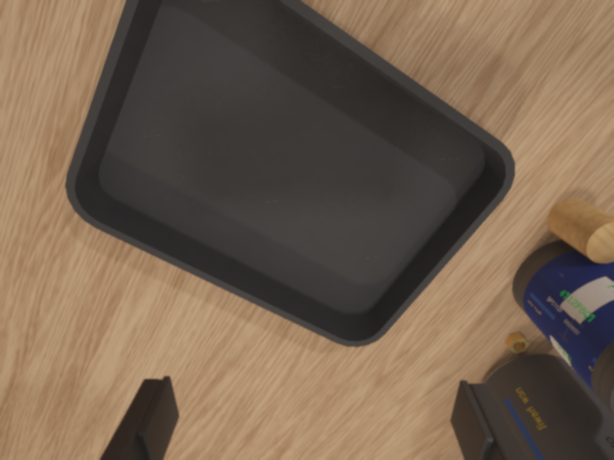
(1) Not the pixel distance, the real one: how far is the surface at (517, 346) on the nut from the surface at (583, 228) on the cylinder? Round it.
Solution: around 11 cm
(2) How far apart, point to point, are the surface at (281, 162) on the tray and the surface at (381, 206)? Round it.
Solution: around 7 cm
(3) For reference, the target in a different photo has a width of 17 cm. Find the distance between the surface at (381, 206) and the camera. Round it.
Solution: around 23 cm
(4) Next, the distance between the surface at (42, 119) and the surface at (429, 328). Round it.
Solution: around 28 cm
